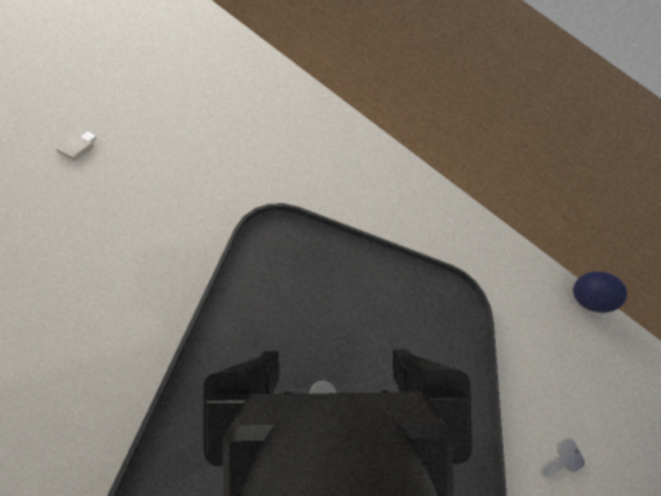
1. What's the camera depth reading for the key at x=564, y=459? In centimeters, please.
approx. 24 centimeters
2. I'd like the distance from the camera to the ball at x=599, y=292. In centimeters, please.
approx. 30.2 centimeters
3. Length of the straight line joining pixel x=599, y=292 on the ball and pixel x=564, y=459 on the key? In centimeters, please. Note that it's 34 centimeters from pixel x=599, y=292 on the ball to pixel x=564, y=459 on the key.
34 centimeters
